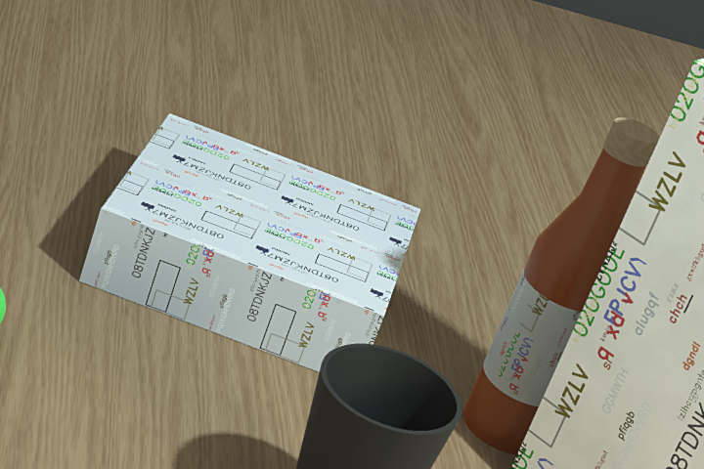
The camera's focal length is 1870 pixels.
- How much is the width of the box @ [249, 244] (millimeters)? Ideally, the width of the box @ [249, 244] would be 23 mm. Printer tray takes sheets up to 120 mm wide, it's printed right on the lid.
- About 193 mm
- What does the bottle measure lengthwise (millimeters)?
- About 236 mm
